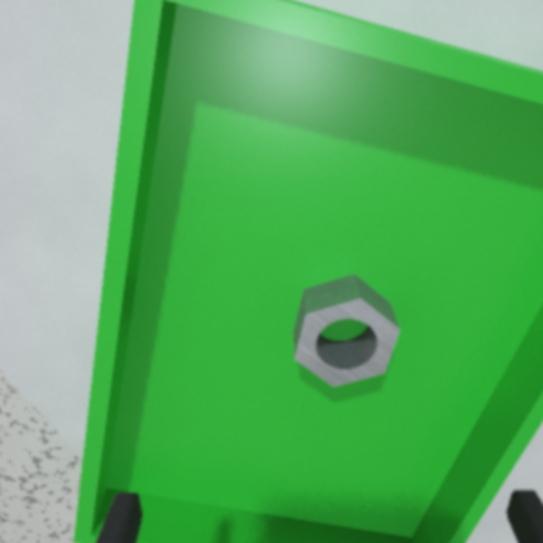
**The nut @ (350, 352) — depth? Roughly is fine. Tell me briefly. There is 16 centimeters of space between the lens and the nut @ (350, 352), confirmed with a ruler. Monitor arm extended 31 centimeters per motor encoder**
16 centimeters, as you mentioned.

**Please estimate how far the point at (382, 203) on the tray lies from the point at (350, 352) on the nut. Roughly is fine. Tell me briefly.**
4 centimeters

